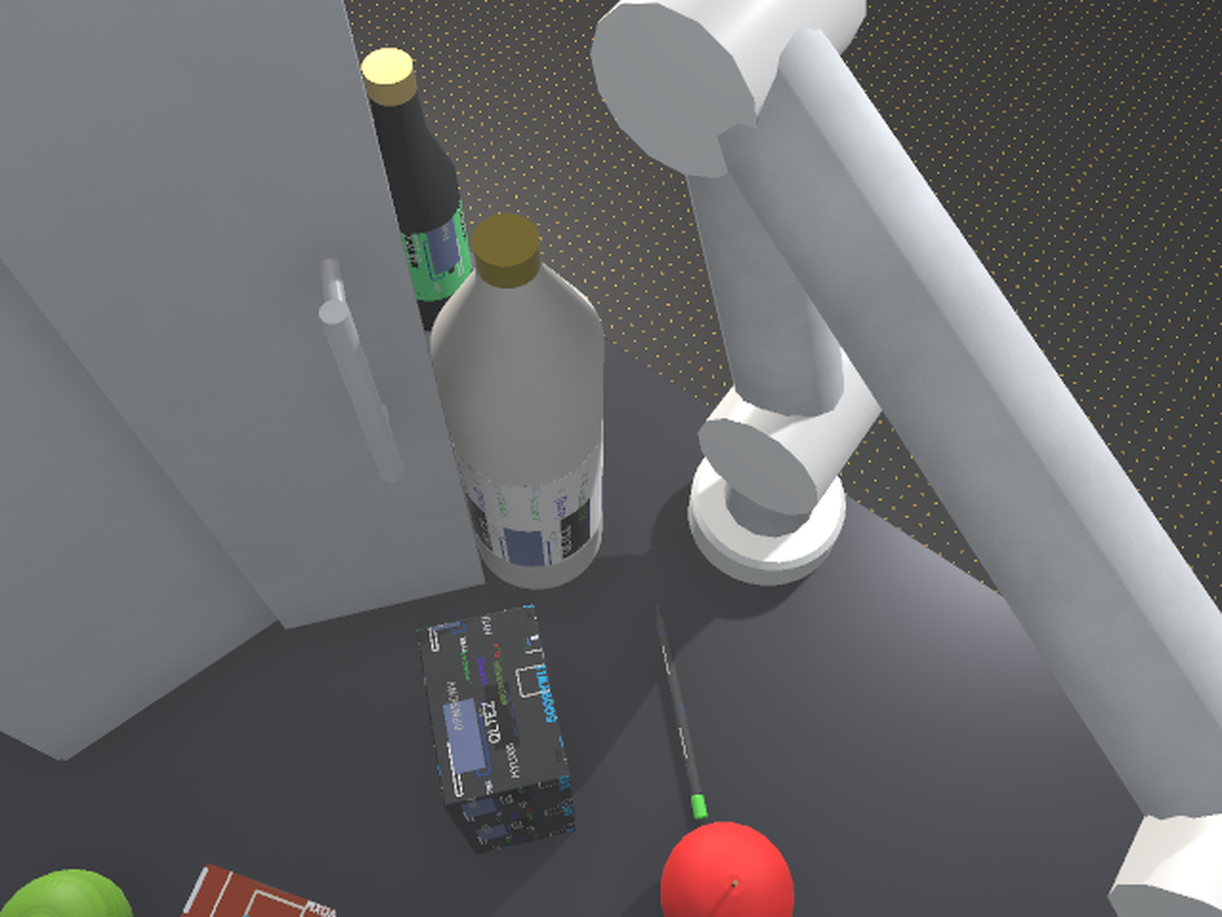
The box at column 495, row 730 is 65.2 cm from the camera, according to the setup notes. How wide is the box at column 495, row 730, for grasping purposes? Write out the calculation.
Depth = 65.2 cm, as given
Edge pixels: (434, 744), (556, 718)
Apparent size = √((556 − 434)² + (744 − 718)²) = 125 px
Focal length ≈ 1070 px
Actual size = depth × apparent size / focal length = 65.2 × 125 / 1070 = 7.6 cm
